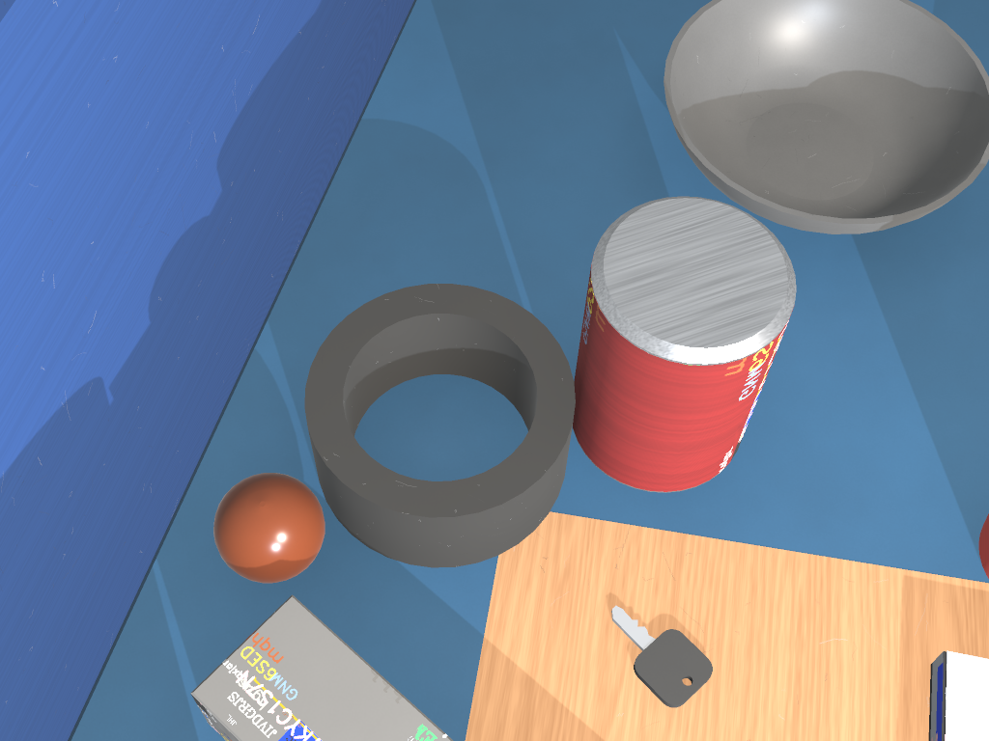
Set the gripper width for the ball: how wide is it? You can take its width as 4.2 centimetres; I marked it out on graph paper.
4.2 centimetres.
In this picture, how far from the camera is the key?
49.9 centimetres.
